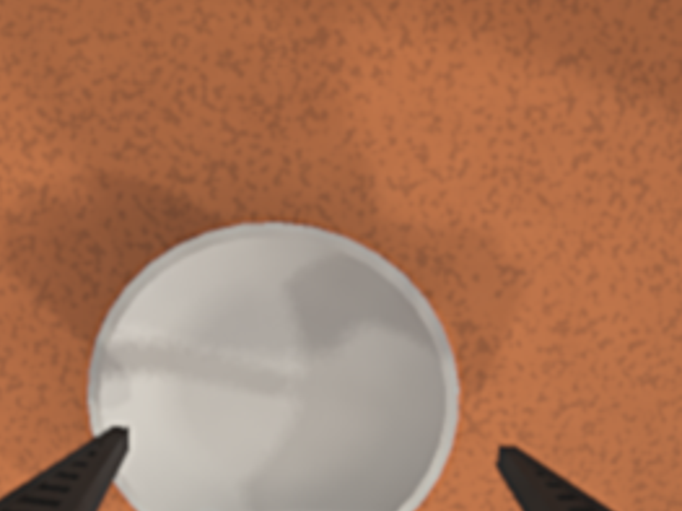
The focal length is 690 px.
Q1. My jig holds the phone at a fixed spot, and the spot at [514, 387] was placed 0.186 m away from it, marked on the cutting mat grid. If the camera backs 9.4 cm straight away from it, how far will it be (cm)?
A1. 28 cm

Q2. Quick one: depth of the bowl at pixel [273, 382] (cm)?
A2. 17.8 cm

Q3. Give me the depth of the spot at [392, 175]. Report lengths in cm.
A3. 17.5 cm

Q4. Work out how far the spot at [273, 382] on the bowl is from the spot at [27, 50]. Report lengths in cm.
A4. 11.1 cm

